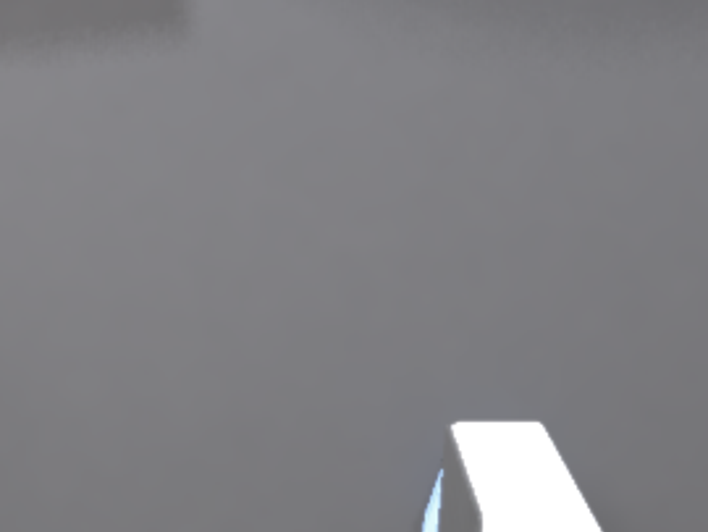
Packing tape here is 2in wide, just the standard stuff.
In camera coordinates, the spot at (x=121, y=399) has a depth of 9in.
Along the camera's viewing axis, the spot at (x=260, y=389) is 8.9in out.
